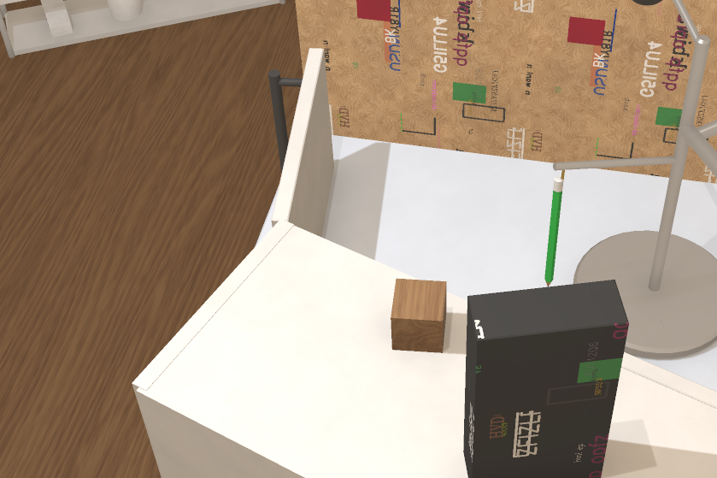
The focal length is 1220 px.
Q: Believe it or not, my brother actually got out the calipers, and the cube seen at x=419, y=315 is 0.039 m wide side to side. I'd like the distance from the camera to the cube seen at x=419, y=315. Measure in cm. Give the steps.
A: Real size ≈ 3.9 cm (from the question)
Endpoints: (391, 313), (445, 317)
Apparent size = √((445 − 391)² + (317 − 313)²) = 54 px
Depth = focal length × real size / apparent size = 1220 × 3.9 / 54 = 88.1 cm
